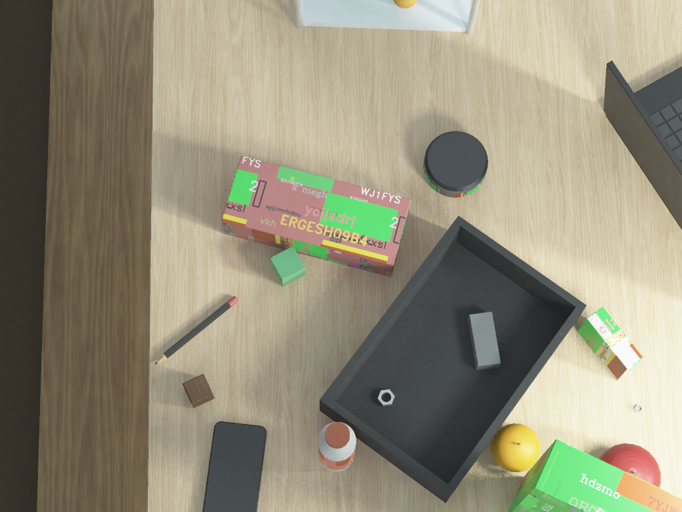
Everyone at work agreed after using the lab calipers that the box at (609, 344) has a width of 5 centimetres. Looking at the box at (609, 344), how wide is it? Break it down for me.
Actual size ≈ 5.0 cm (as stated)
There's nothing to calculate: the width is 5.0 cm.
